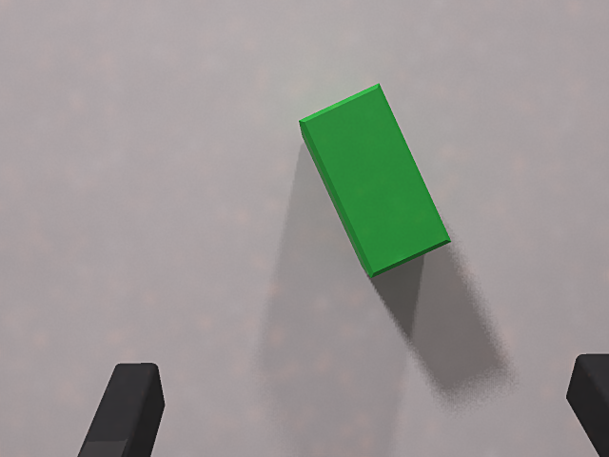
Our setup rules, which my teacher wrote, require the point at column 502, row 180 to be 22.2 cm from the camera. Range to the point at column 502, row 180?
19.1 cm
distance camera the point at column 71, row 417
19.7 cm
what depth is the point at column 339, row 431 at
19.5 cm
